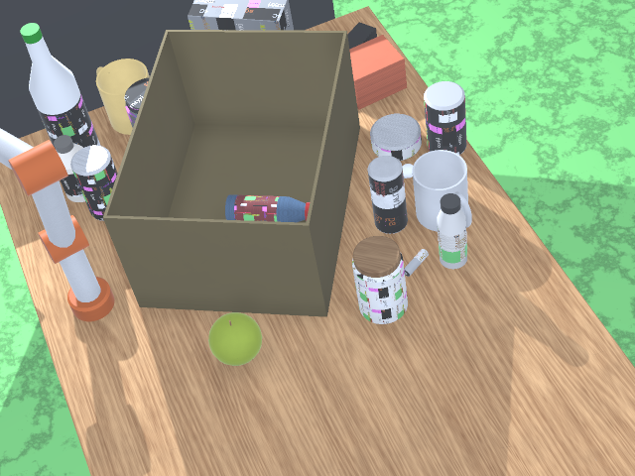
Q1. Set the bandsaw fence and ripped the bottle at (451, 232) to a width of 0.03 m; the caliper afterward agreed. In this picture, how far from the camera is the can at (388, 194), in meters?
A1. 1.31 m

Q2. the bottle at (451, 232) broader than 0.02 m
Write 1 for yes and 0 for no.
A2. 1

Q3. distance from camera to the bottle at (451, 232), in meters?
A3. 1.27 m

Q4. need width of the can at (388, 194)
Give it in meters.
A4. 0.04 m

